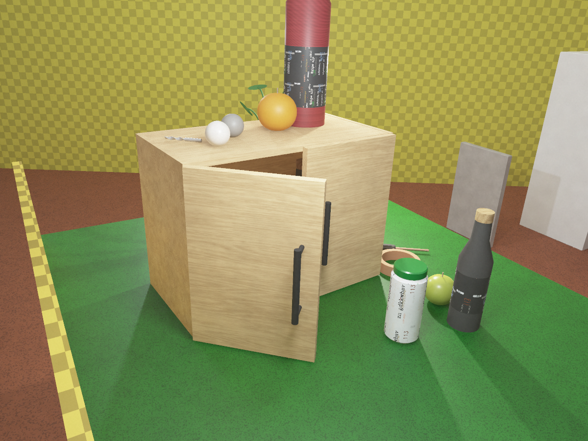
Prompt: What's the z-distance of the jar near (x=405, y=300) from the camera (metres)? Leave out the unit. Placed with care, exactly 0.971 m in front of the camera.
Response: 0.971

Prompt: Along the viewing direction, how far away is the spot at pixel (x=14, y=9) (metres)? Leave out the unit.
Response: 4.112

